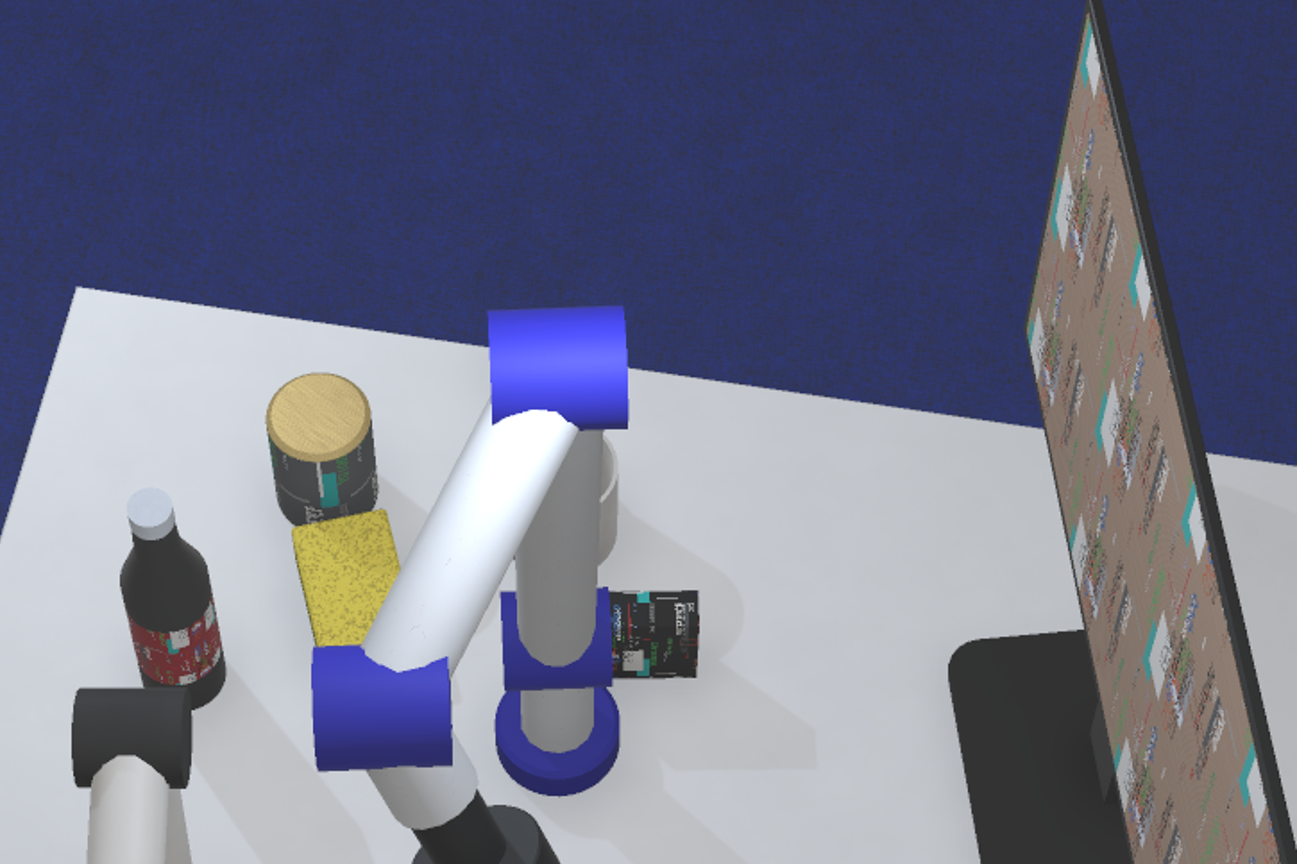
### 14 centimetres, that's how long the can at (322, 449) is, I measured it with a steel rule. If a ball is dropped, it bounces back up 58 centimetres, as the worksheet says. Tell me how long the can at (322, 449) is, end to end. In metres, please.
It's 0.14 meters long.

